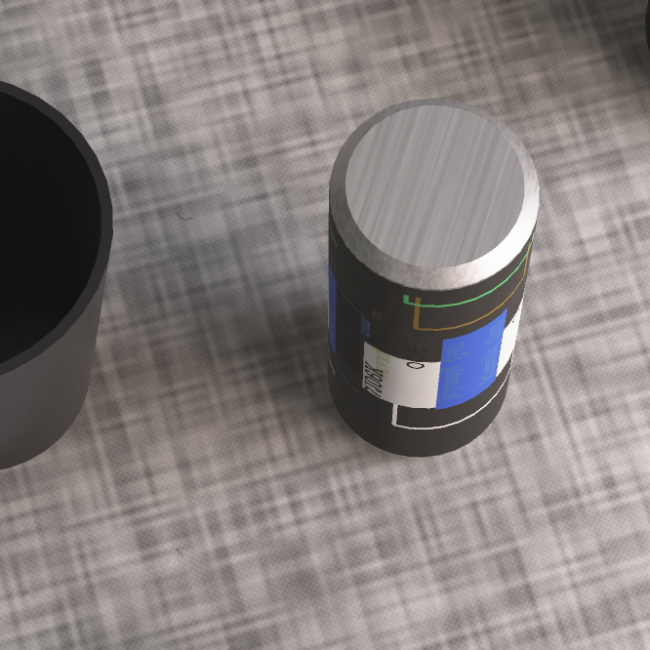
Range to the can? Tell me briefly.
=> 68 cm.
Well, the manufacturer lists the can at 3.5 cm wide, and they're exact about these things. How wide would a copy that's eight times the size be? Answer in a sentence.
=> That would be 28 cm.
